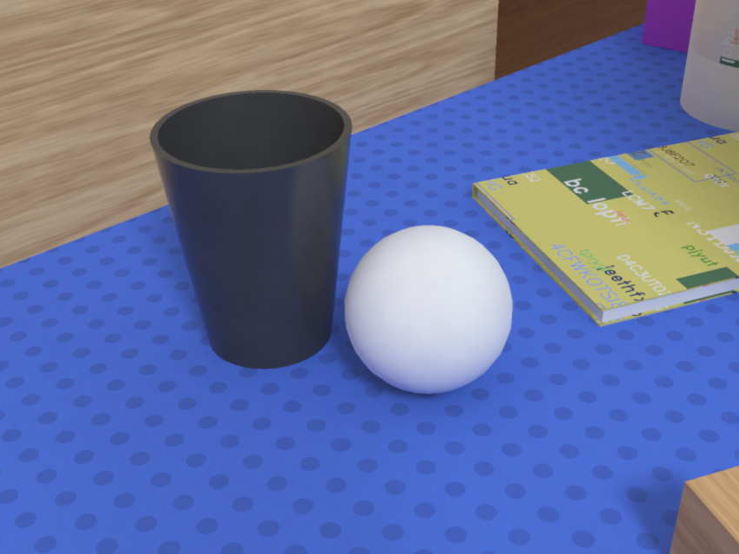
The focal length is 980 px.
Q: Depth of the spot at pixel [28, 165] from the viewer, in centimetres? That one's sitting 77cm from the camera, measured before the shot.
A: According to the information above, 77 cm.
